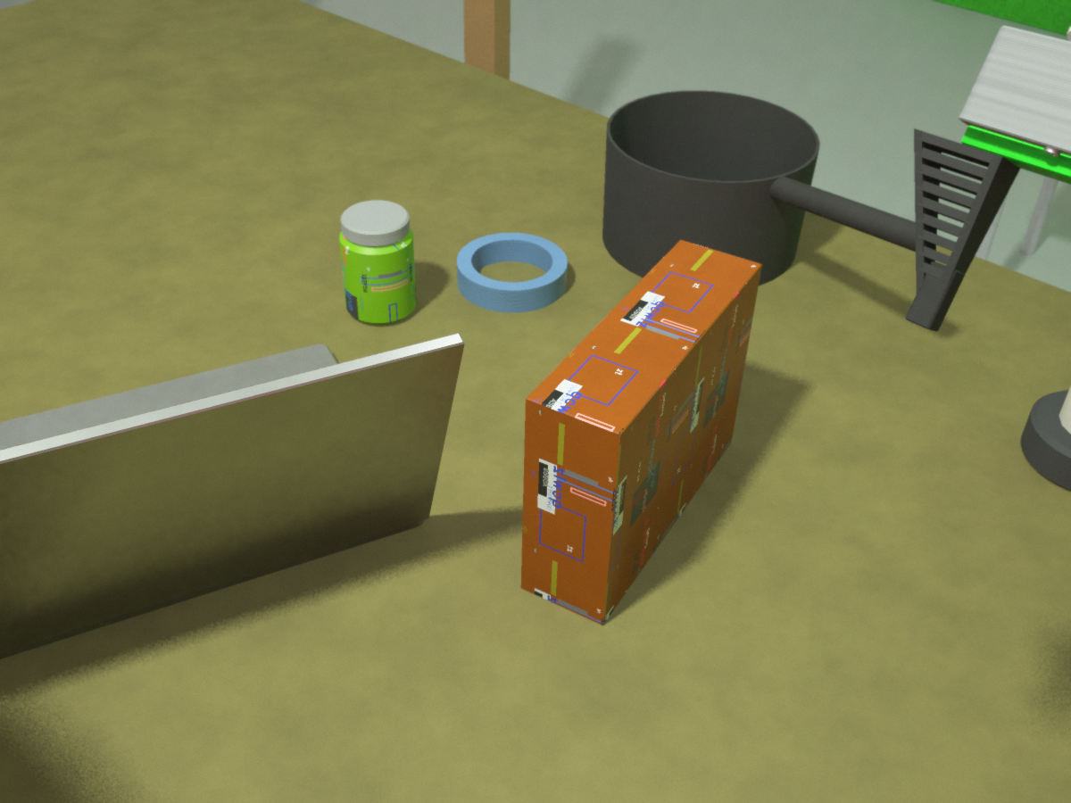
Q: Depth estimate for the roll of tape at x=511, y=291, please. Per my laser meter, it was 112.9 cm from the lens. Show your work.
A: Distance ≈ 112.9 cm (from the question)
So the depth is 112.9 cm.
